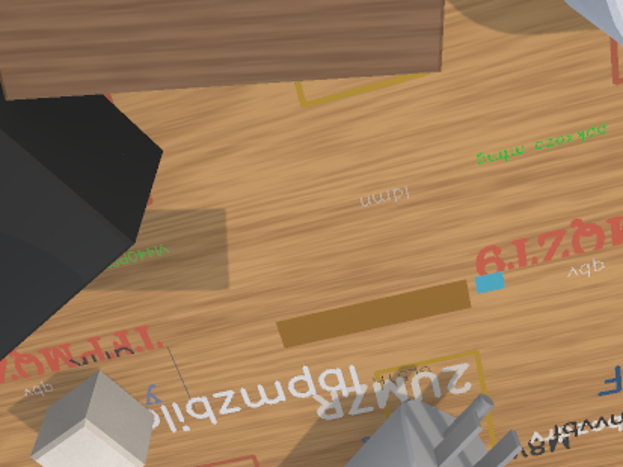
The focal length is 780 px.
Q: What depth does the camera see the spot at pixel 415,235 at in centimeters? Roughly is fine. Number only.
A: 20
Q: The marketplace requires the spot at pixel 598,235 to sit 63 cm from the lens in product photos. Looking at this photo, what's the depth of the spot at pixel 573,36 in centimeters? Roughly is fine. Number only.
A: 18
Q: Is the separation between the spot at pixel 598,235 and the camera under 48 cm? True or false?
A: True
